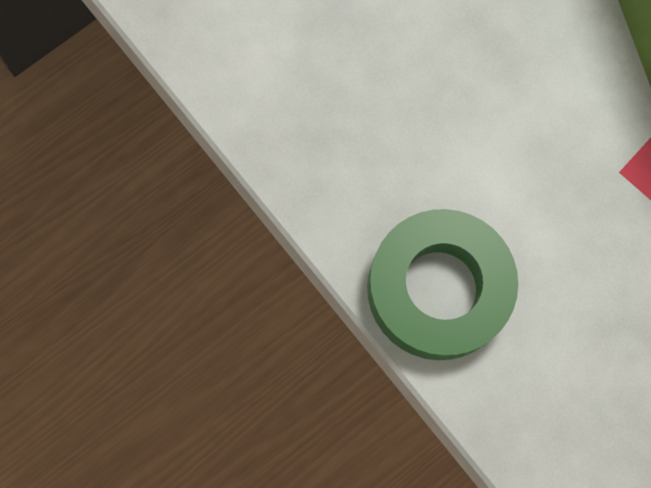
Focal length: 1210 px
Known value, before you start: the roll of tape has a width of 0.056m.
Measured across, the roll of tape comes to 0.056m.
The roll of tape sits 0.464m from the camera.
